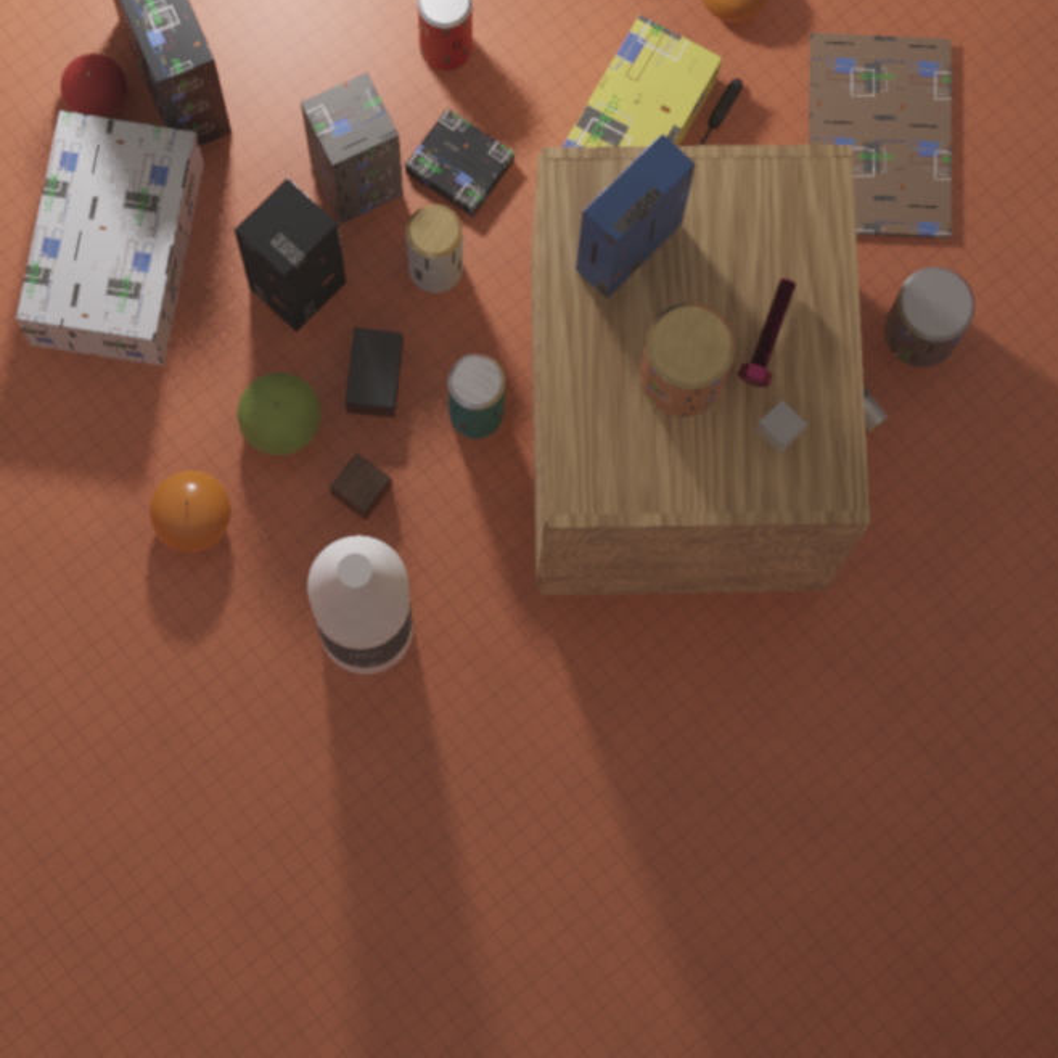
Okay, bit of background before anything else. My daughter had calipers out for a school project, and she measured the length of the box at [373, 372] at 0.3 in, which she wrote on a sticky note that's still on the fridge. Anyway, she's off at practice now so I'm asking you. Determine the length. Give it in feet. That 0.3 in doesn't fit this picture. I'd estimate 0.3 ft.
